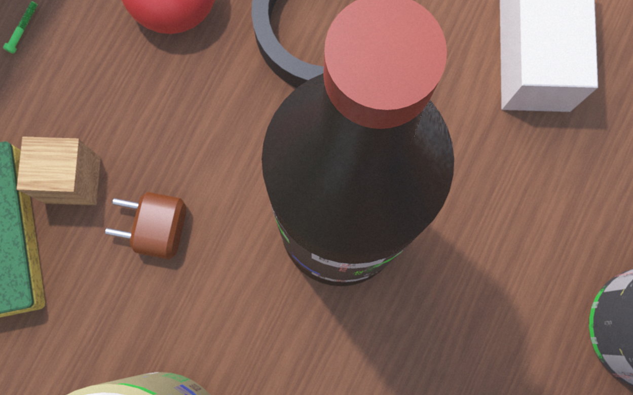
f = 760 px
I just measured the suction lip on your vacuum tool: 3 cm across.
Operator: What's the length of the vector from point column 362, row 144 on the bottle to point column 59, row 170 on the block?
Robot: 27.4 cm
